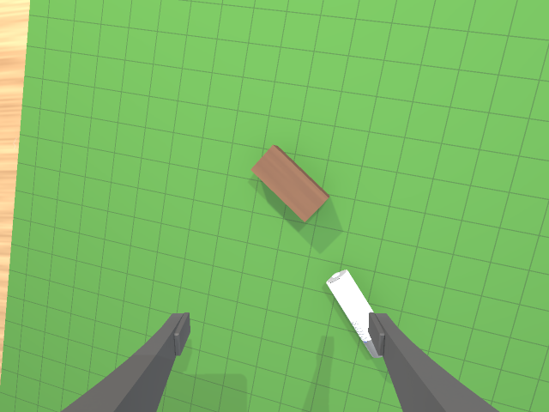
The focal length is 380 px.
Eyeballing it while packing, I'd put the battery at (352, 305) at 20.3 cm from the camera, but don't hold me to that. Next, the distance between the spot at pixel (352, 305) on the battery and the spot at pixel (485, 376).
8.6 cm.

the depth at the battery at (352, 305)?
20.9 cm.

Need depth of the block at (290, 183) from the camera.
20.9 cm.

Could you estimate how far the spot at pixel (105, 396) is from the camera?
9.6 cm.

